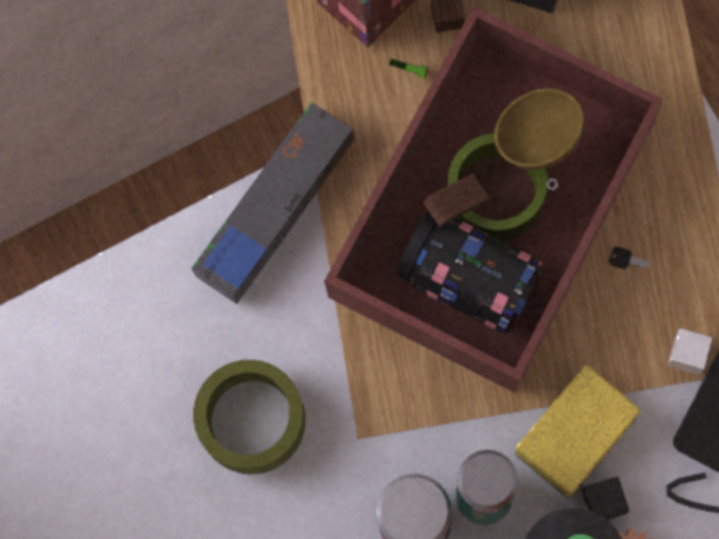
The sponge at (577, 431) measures 0.07 metres across.
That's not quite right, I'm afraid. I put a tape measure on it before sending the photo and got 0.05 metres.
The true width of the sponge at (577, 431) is 0.05 metres.
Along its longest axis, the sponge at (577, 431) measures 0.08 metres.
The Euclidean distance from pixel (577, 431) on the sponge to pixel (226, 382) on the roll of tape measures 0.25 metres.
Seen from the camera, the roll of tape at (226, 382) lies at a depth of 1.42 metres.
